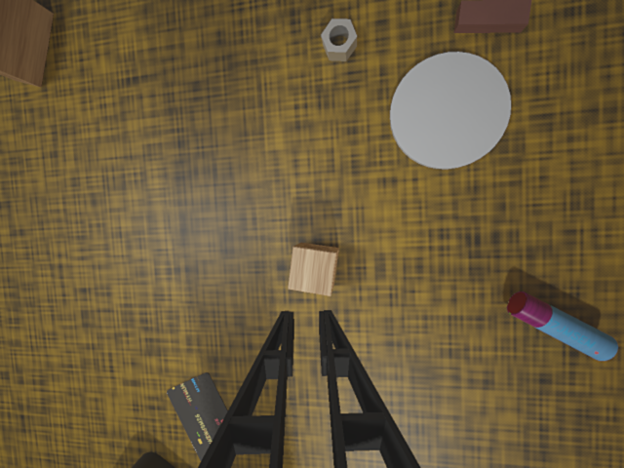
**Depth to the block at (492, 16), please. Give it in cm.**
21 centimeters

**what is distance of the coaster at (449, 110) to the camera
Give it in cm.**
22.4 centimeters

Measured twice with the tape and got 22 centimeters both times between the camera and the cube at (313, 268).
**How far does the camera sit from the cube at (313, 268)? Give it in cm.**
22 centimeters

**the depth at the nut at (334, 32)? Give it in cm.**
23.4 centimeters

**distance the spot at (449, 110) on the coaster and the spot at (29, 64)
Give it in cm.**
40.3 centimeters

